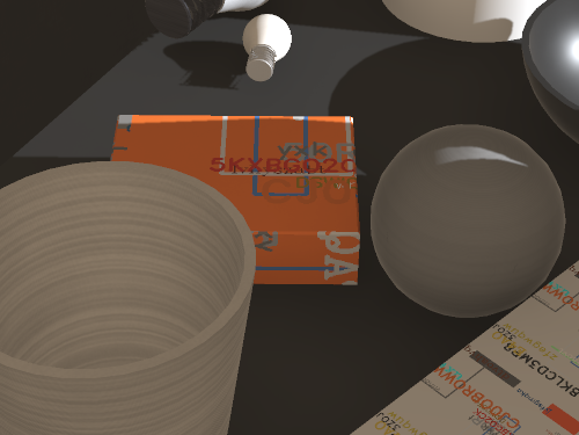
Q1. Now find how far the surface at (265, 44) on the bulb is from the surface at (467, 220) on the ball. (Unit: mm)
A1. 178

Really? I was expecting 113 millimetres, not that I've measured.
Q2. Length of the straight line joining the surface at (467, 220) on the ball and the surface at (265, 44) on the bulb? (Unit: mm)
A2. 178

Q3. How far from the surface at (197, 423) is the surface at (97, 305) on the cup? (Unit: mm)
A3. 68

